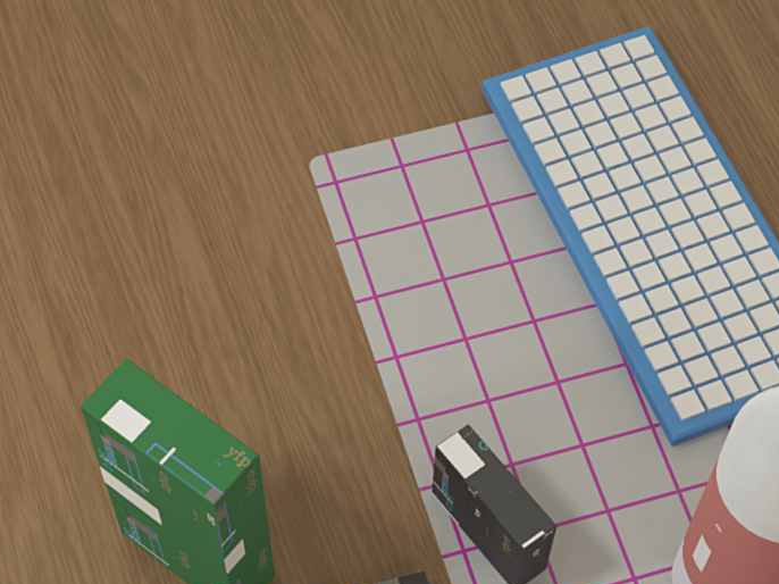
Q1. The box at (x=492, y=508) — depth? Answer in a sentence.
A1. It's 1002 mm away.

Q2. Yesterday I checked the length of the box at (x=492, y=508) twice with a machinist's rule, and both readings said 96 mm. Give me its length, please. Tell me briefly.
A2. 96 mm.

